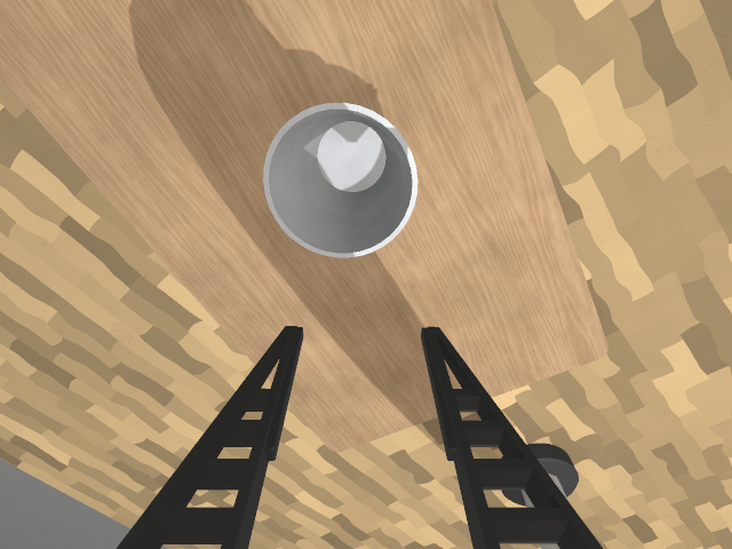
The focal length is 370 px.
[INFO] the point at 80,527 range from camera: 1994 mm.
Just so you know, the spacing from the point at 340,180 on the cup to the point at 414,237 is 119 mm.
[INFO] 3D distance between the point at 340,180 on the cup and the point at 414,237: 119 mm.
